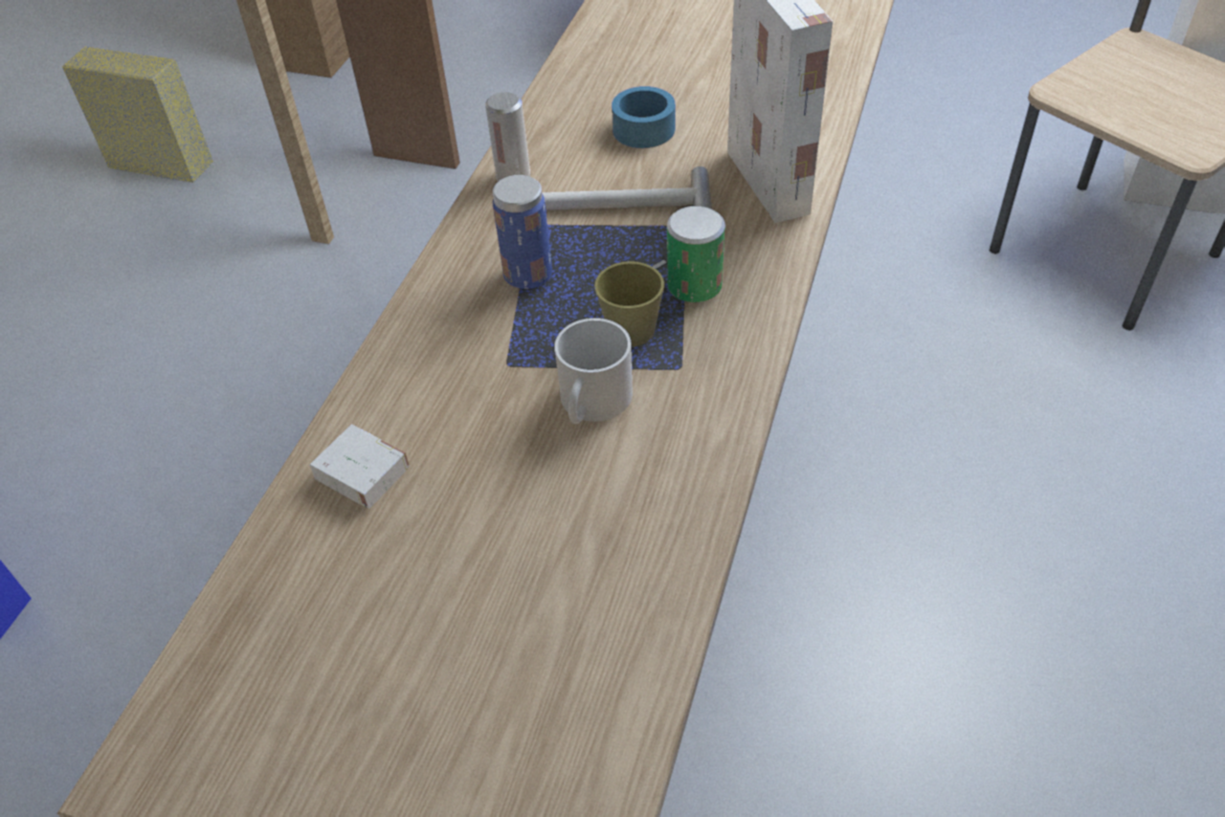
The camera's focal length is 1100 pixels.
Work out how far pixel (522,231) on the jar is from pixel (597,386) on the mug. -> 0.26 m
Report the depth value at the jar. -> 1.43 m
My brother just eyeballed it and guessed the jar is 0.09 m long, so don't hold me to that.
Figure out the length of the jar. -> 0.15 m
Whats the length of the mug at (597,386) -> 0.13 m
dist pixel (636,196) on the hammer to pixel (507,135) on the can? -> 0.21 m
